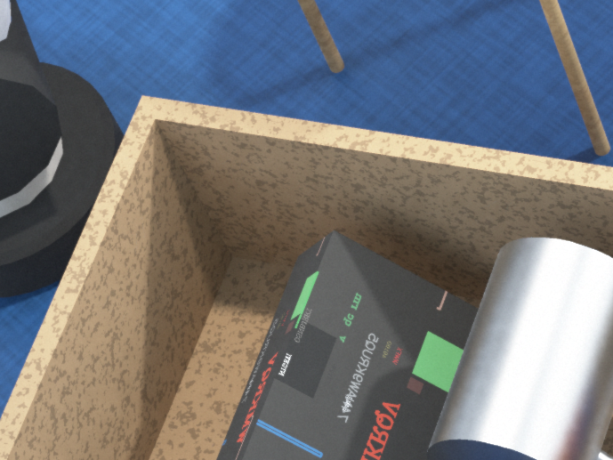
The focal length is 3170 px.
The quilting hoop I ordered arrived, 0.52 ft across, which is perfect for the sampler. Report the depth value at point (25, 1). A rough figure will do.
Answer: Approximately 5 ft.
